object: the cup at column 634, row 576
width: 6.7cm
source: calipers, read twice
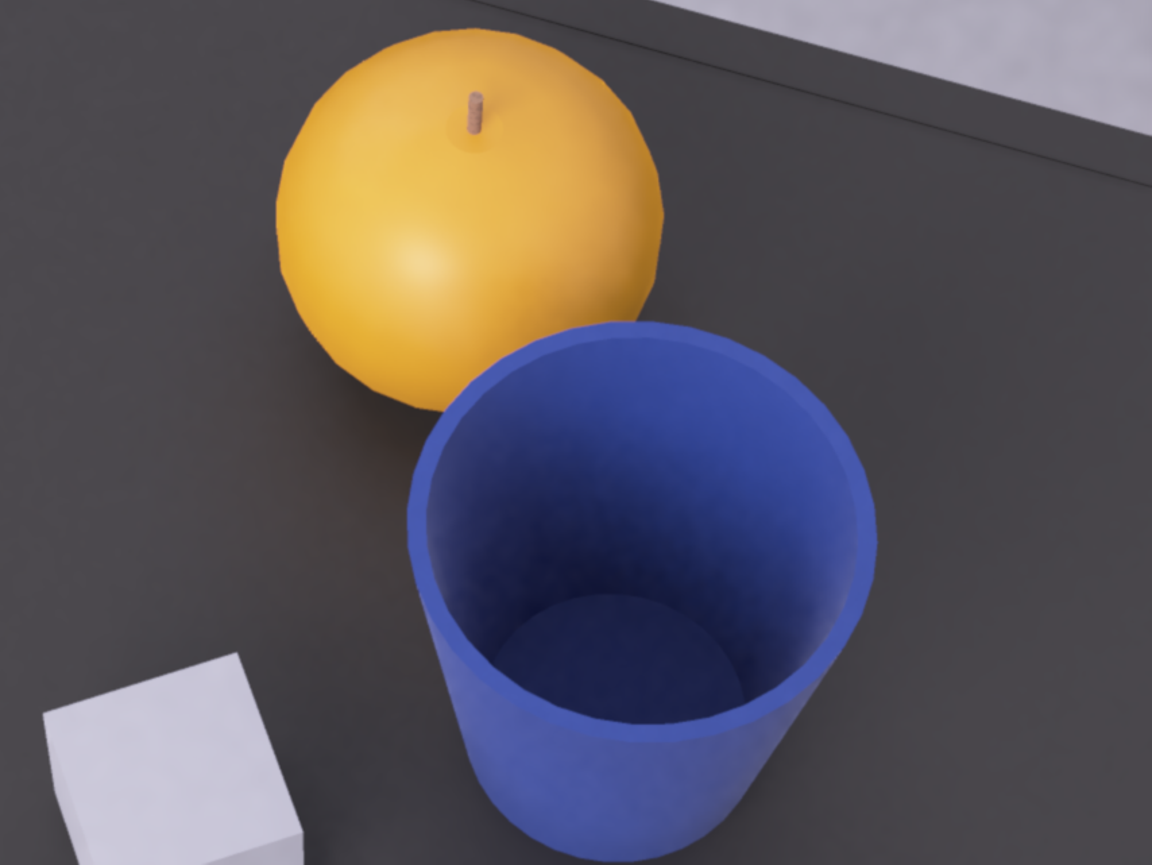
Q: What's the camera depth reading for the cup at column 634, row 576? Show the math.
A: True size = 6.7 cm (your figure)
Opposite edges: (425, 446), (804, 702)
Size in the image = sqrt((804 - 425)**2 + (702 - 446)**2) = 457 px
Focal length ~ 4140 px
Distance = focal length * true size / size in the image = 4140 * 6.7 / 457 = 60.7 cm
